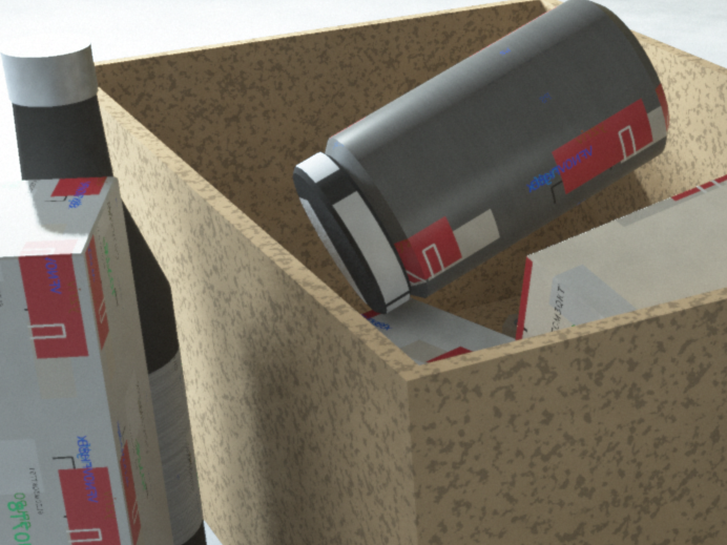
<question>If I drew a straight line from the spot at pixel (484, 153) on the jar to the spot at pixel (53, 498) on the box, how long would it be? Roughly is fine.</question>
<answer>About 0.22 m</answer>
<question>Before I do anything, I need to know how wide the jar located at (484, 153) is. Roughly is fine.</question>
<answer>About 0.07 m</answer>
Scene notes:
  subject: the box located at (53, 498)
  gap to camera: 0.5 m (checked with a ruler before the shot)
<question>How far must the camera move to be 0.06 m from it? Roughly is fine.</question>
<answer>0.44 m</answer>
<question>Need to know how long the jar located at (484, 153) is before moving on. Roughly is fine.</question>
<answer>About 0.15 m</answer>
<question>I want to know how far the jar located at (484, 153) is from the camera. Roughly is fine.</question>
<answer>About 0.63 m</answer>
